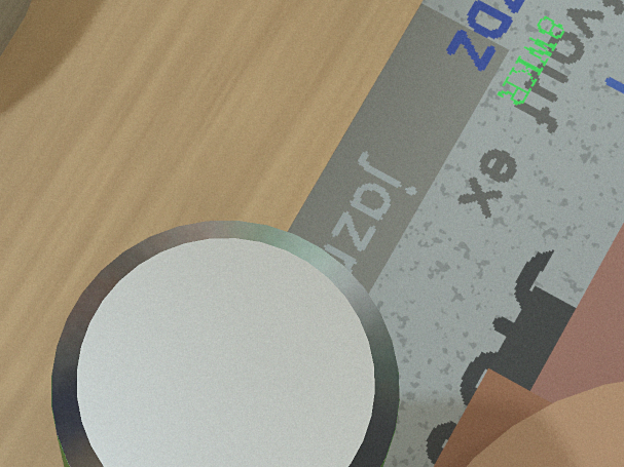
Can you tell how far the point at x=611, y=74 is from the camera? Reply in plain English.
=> Roughly 564 mm.
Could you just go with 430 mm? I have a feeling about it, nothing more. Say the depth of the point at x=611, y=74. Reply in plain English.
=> That's 564 mm.
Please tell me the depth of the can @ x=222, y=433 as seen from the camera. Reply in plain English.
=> Somewhere near 402 mm.
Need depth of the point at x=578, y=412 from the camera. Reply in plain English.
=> The depth is 519 mm.
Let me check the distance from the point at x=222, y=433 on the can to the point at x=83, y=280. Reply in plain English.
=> About 149 mm.
